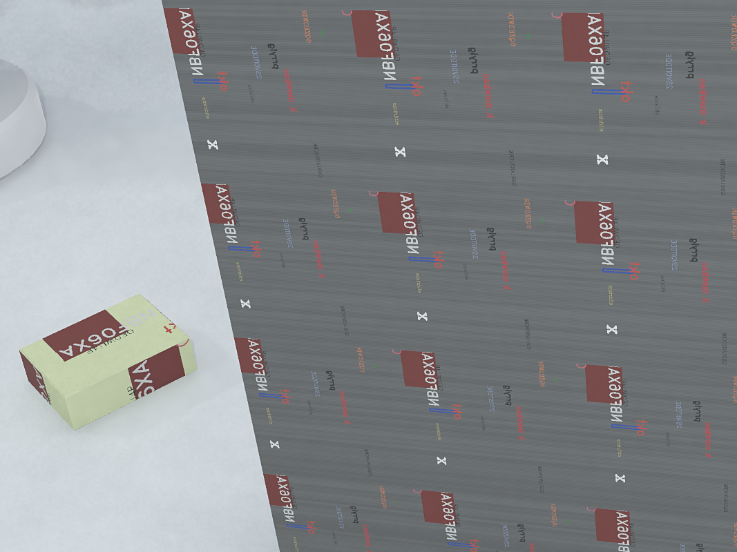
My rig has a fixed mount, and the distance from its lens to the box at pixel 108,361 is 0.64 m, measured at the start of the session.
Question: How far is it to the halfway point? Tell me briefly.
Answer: Going by the figure you gave, it's 0.32 m.

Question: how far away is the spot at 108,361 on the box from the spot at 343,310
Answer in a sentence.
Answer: From the spot at 108,361 on the box to the spot at 343,310 it is 0.194 m.

